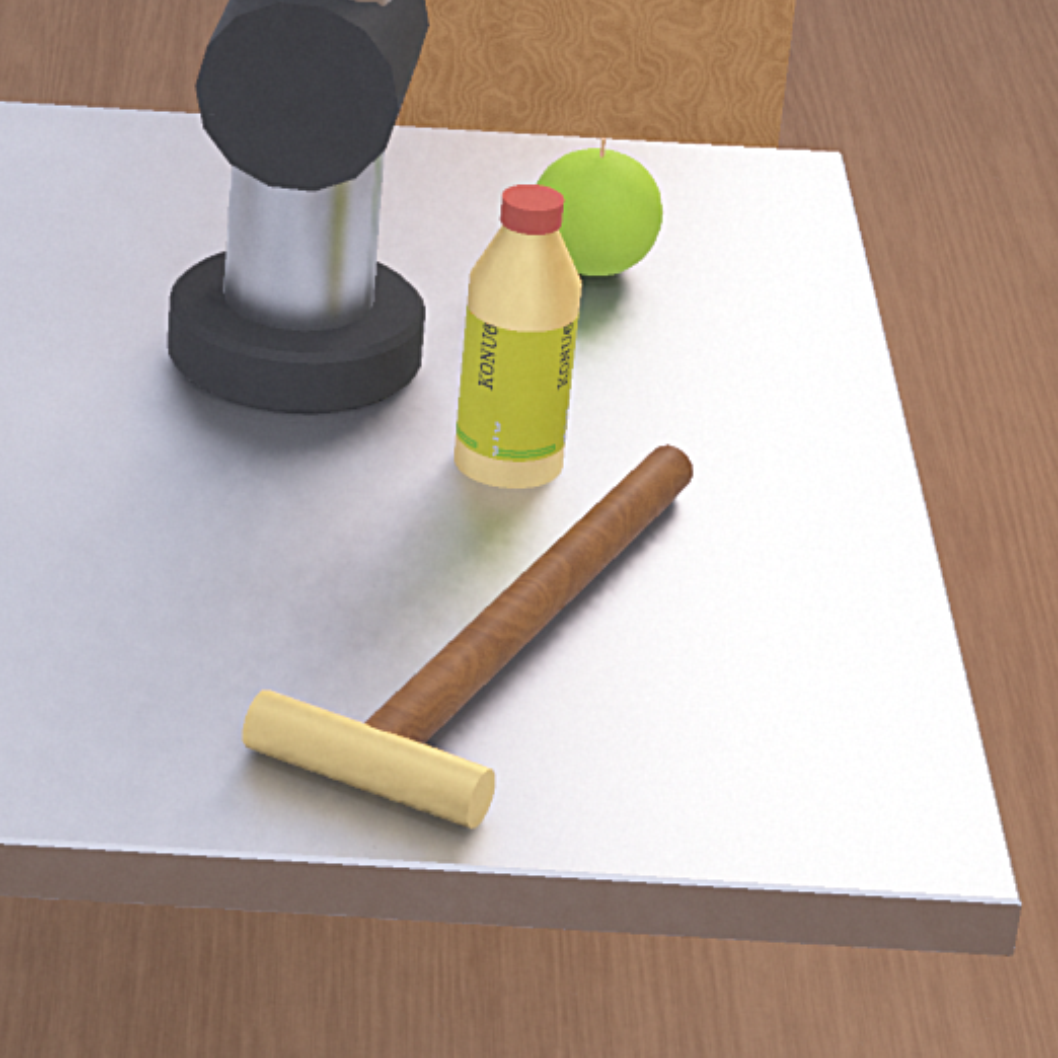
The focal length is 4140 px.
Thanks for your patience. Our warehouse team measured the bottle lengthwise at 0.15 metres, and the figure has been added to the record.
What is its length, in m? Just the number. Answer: 0.15
